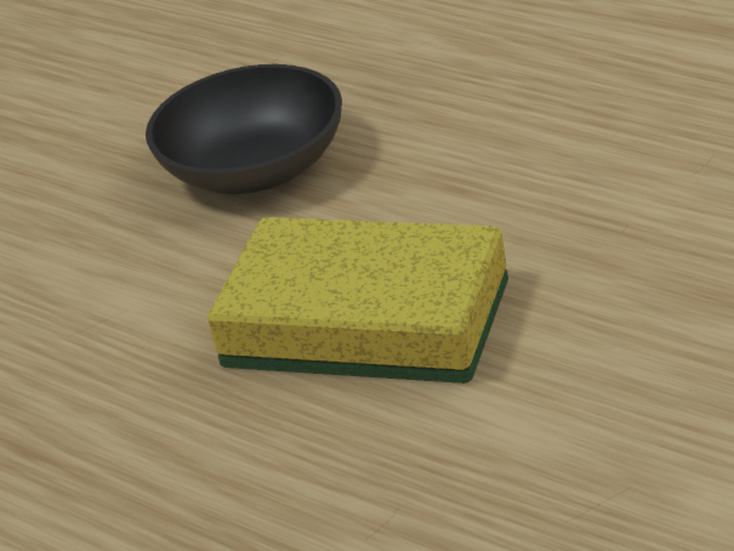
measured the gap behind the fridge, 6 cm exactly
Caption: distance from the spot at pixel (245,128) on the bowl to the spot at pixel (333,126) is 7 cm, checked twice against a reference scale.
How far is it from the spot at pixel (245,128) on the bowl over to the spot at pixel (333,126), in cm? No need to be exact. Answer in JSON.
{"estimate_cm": 7}
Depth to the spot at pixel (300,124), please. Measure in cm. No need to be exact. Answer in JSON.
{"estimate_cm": 90}
